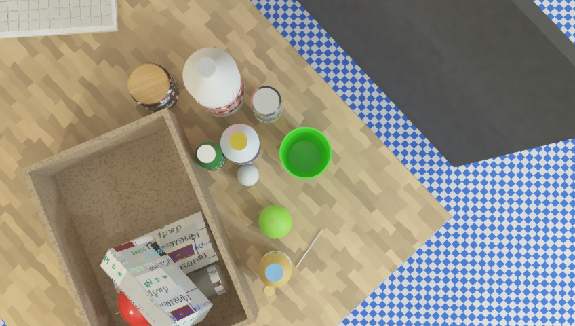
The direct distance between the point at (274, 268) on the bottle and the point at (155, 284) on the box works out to 0.6 feet.
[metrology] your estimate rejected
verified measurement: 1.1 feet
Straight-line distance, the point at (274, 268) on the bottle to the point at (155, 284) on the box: 1.1 feet.
